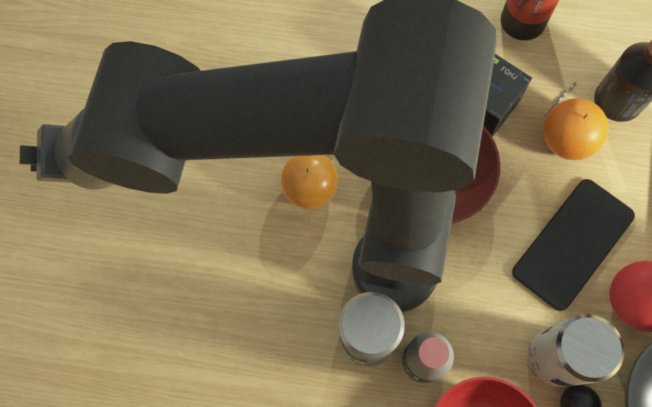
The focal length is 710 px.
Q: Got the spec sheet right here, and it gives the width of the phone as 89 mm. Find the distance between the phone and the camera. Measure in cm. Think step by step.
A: Physical size ≈ 8.9 cm (given)
Edges: (547, 224), (600, 264)
Size in the image = √((600 − 547)² + (264 − 224)²) = 66 px
Distance = focal length × physical size / size in the image = 710 × 8.9 / 66 = 95.7 cm
